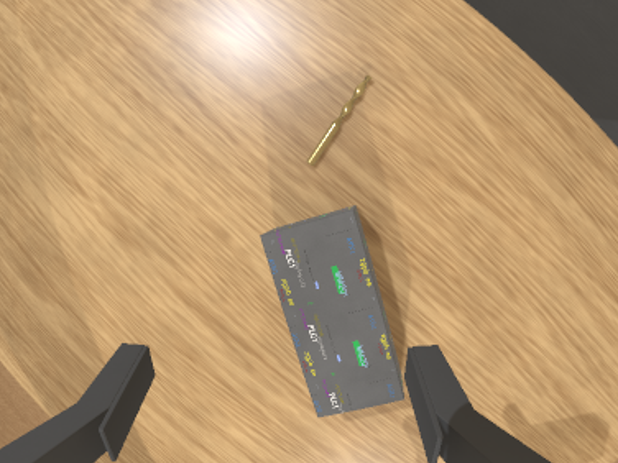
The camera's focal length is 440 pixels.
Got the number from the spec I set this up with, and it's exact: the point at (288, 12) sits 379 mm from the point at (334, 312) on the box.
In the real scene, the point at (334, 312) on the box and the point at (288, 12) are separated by 379 mm, point to point.
